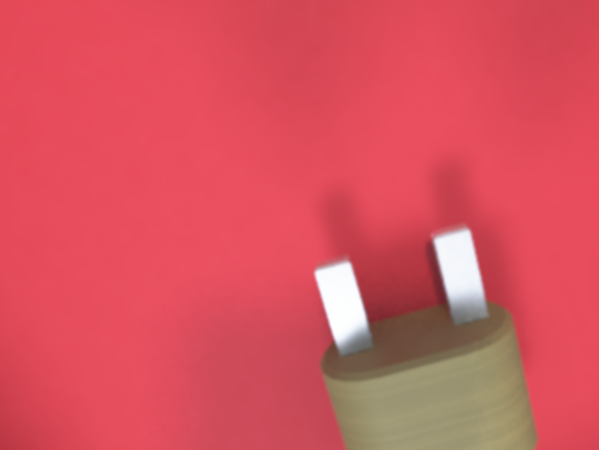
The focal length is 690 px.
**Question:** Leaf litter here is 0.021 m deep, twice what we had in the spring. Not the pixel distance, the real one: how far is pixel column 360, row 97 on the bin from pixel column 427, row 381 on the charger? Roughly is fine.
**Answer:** 0.05 m

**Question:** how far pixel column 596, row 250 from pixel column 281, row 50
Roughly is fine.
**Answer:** 0.07 m

